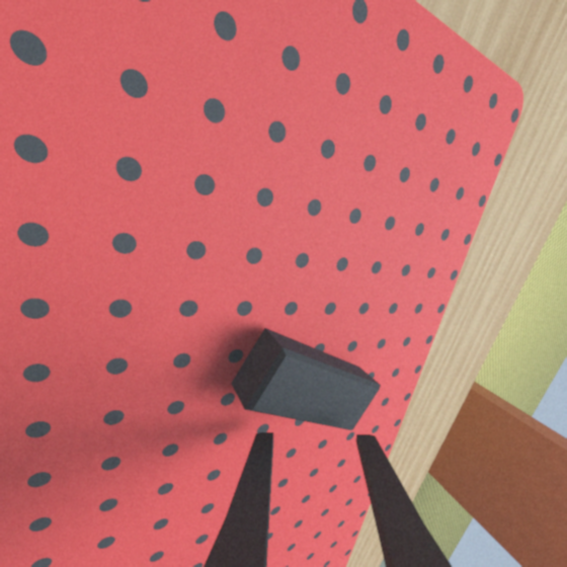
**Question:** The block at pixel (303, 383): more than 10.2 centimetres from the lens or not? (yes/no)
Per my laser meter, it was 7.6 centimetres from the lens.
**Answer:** No

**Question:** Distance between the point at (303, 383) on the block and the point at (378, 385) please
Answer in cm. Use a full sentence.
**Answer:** A straight line from the point at (303, 383) on the block to the point at (378, 385) would be 3.1 centimetres long.

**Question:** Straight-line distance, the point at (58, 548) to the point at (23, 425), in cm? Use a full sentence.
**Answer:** As the crow flies, the point at (58, 548) to the point at (23, 425) is 3.9 centimetres.

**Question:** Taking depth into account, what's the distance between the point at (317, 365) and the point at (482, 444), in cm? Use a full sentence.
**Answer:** Measured point to point, the point at (317, 365) and the point at (482, 444) are 197.6 centimetres apart.

